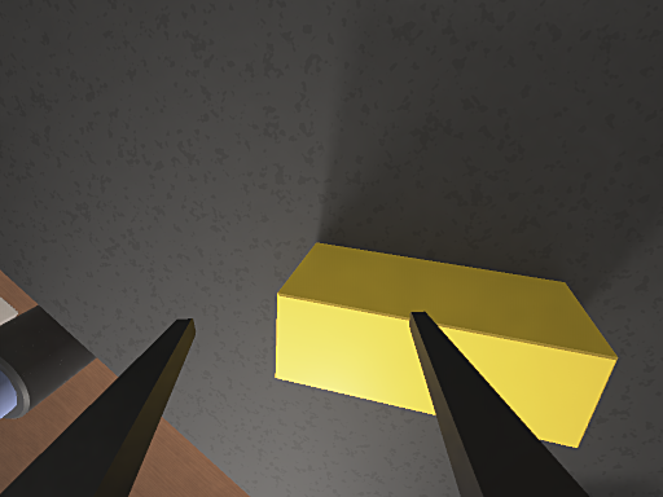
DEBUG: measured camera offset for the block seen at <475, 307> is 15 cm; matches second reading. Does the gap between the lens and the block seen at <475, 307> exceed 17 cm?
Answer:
No
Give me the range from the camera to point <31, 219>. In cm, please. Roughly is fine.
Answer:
Approx. 24 cm
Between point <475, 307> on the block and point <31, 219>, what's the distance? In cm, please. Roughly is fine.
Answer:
Approx. 26 cm
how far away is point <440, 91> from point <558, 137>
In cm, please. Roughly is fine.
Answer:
Approx. 5 cm
